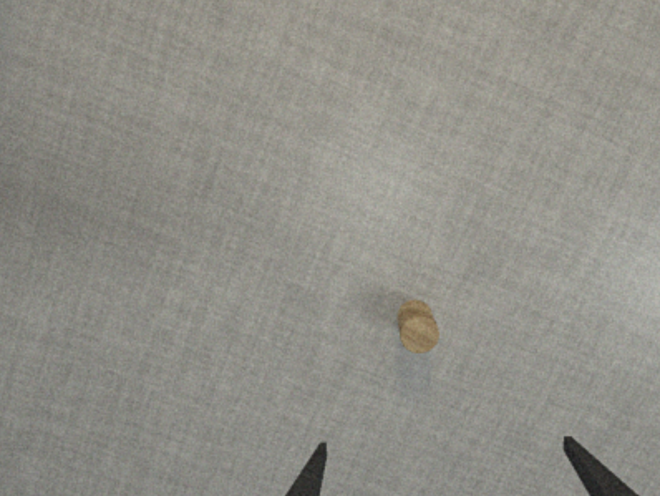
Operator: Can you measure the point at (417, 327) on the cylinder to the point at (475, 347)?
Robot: 0.054 meters
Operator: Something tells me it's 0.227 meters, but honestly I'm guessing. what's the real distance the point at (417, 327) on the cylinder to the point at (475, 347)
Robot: 0.054 meters
